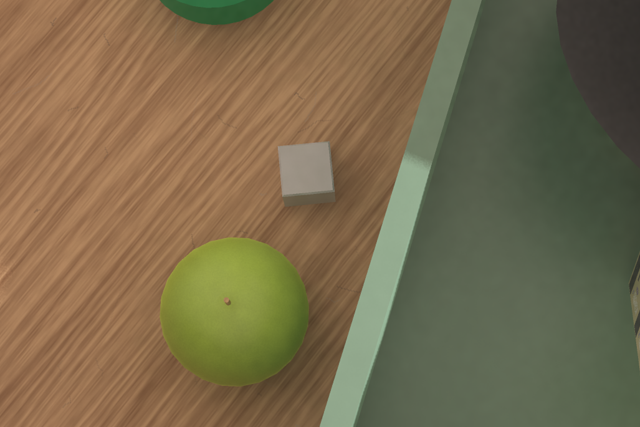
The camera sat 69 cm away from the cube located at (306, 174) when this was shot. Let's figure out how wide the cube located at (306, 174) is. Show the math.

Depth ≈ 69.0 cm (given)
Edges: (280, 176), (332, 171)
Span in the image = √((332 − 280)² + (176 − 171)²) = 52 px
Focal length ≈ 1350 px
Actual span = depth × span in the image ÷ focal length = 69.0 × 52 ÷ 1350 = 2.7 cm
